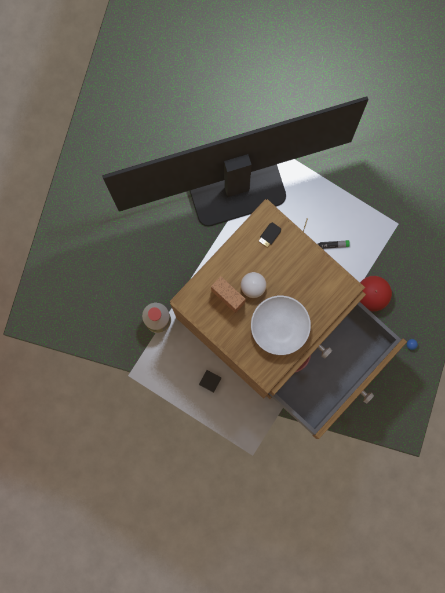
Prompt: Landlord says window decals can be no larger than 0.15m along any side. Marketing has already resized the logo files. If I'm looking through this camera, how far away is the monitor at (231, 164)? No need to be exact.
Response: Approximately 2.6m.

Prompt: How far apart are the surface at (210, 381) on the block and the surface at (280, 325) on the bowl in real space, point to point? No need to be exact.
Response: Approximately 0.3m.

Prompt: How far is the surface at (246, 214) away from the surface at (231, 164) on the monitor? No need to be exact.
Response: Approximately 0.3m.

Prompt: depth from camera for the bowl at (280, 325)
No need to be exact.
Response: Approximately 2.5m.

